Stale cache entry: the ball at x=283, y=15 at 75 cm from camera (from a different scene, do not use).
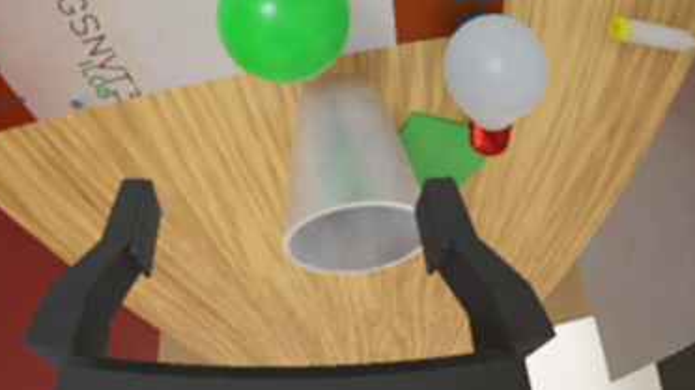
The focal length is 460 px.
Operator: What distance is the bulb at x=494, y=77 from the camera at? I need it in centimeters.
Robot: 19.4 cm
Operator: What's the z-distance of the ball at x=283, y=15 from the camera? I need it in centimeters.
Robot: 15 cm
